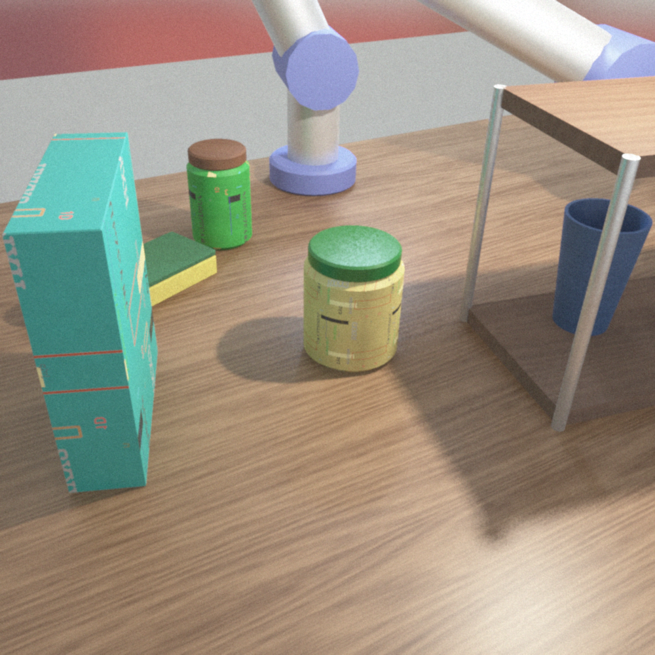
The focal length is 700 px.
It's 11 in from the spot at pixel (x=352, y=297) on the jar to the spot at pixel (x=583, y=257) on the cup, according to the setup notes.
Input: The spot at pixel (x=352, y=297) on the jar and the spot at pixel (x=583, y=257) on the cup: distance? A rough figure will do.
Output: It's 11 in.
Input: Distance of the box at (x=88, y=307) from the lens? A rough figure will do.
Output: That's 22 in.
